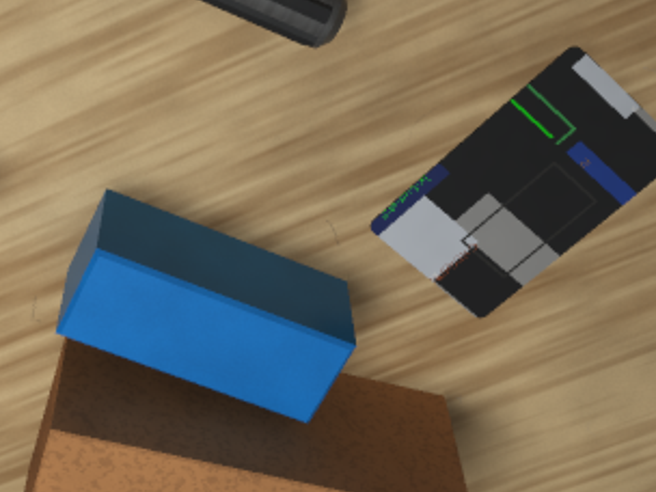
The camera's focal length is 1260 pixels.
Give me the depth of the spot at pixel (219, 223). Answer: That's 39.9 cm.
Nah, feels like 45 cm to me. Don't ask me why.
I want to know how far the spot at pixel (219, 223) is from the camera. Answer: It's 39.9 cm away.
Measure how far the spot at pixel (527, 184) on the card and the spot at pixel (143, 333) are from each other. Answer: It's about 12.8 cm.
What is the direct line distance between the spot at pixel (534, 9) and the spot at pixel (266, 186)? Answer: They're about 9.7 cm apart.
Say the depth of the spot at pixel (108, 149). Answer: About 38.2 cm from the camera.
